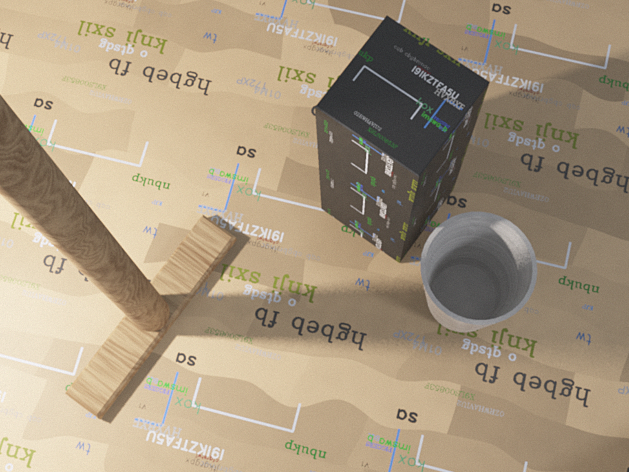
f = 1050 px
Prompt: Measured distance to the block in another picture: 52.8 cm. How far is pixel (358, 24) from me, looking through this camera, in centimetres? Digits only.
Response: 81.4

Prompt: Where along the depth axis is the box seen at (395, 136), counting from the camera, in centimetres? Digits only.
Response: 57.7

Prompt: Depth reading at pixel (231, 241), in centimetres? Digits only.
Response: 76

